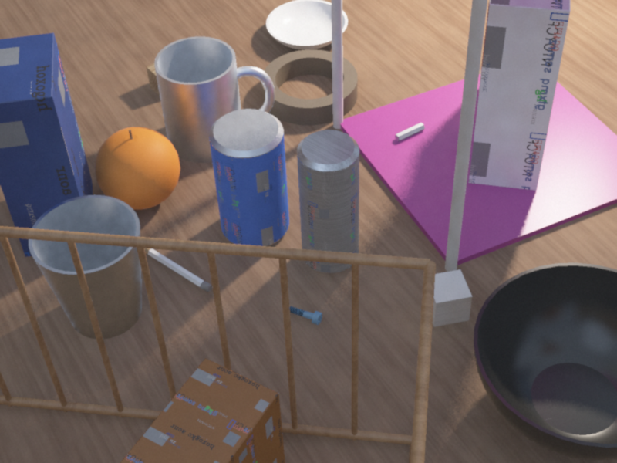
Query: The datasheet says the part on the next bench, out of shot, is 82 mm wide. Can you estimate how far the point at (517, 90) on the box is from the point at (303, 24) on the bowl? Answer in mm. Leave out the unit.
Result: 379
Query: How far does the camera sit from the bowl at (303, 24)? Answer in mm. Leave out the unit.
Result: 1181
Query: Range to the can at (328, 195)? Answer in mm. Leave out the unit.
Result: 826
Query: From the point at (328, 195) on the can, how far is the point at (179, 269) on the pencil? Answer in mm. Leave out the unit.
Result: 169
